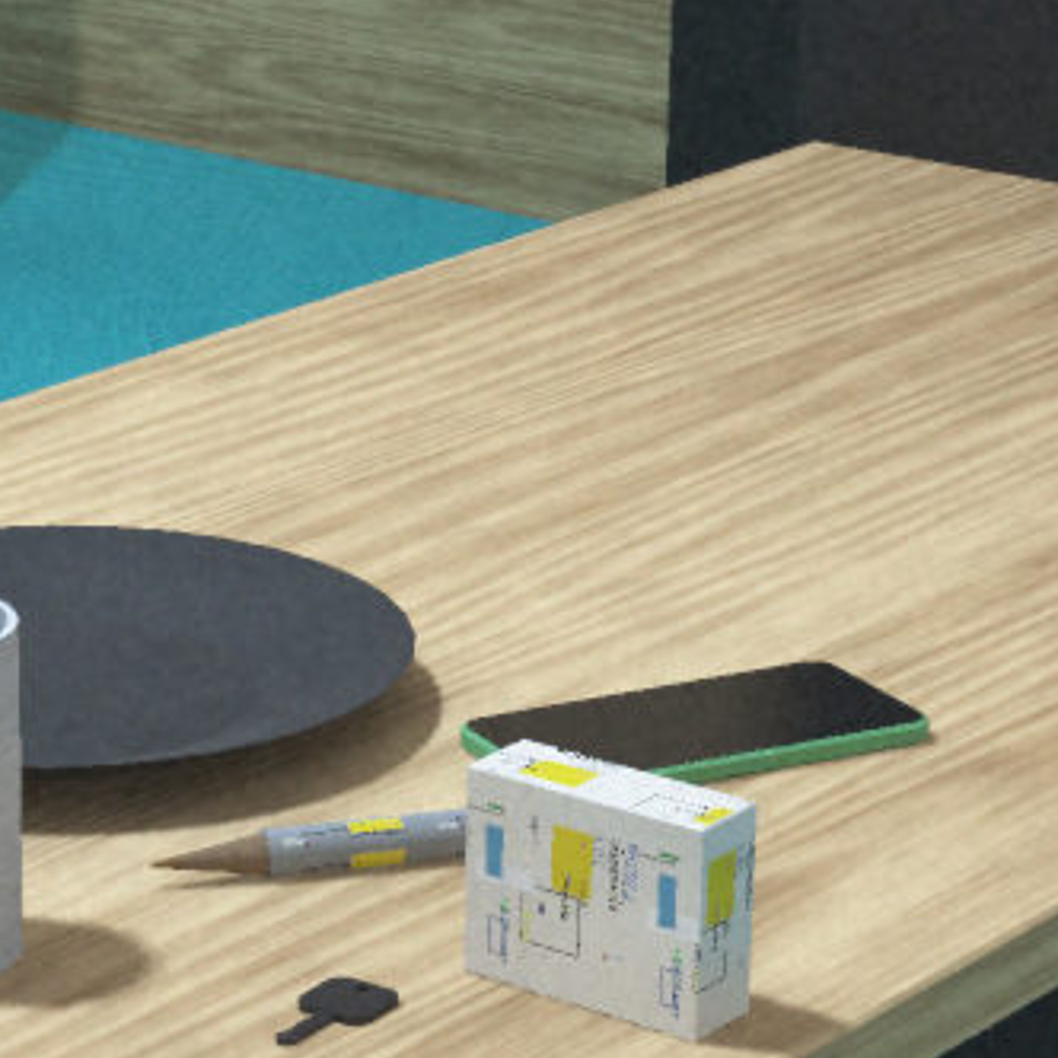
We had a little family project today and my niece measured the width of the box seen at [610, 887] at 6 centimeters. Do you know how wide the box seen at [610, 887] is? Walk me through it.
Physical size: about 6.0 cm (from the question)
No estimate is needed, so the answer is 6.0 cm.
